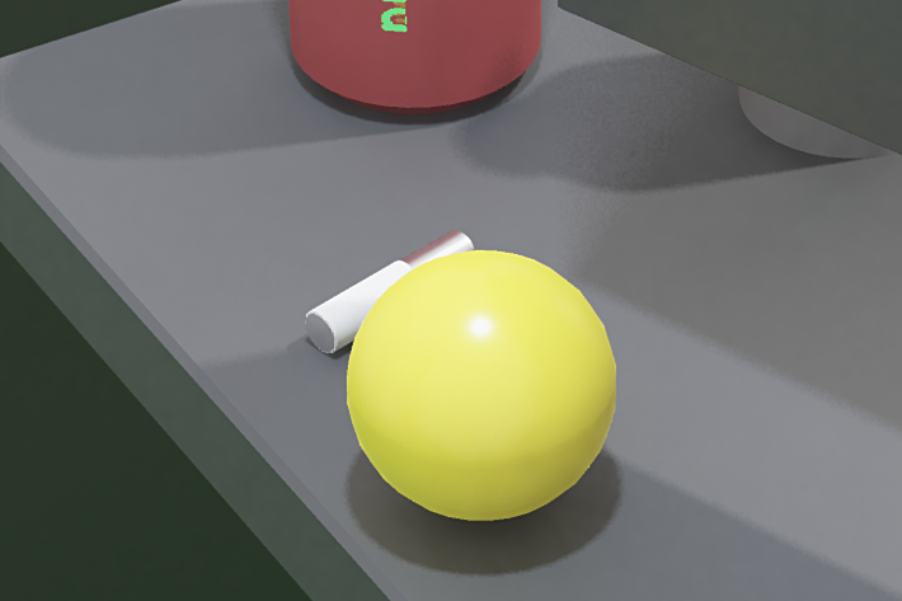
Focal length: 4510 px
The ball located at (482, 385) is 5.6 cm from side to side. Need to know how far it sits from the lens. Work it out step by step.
True size = 5.6 cm (as stated)
Endpoints: (347, 385), (615, 385)
Apparent size = 615 - 347 = 268 px
Depth = focal length · true size / apparent size = 4510 · 5.6 / 268 = 94.2 cm
